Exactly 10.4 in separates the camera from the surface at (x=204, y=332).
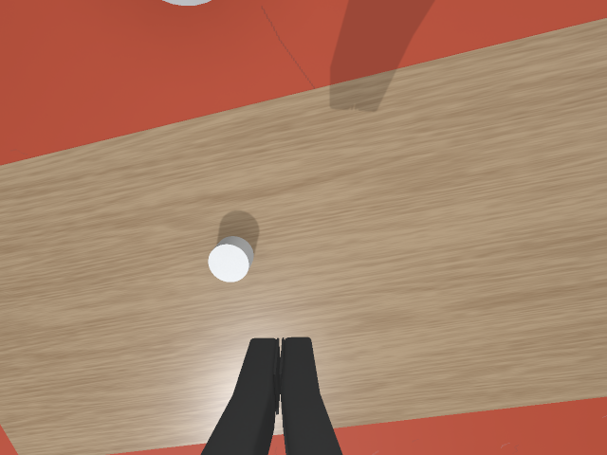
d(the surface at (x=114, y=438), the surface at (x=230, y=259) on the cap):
8.2 in.
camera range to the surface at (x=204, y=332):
10.4 in.
